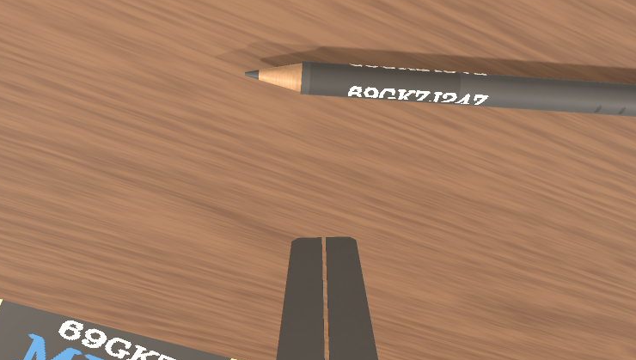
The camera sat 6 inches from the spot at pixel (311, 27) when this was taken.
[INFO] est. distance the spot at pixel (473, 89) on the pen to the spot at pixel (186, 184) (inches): 4
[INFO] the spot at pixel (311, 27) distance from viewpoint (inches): 6
